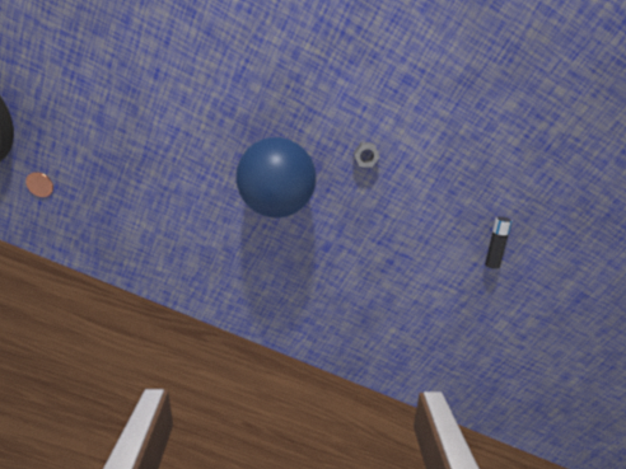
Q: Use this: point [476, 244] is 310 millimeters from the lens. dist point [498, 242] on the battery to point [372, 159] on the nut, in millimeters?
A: 109 mm
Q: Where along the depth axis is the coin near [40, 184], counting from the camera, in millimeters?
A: 286 mm
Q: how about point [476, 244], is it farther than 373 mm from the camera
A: Nope
